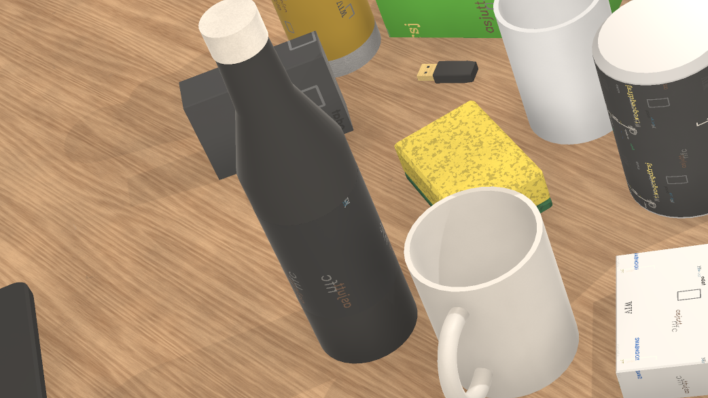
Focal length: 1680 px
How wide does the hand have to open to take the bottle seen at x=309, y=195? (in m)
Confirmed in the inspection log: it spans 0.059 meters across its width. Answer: 0.059 meters
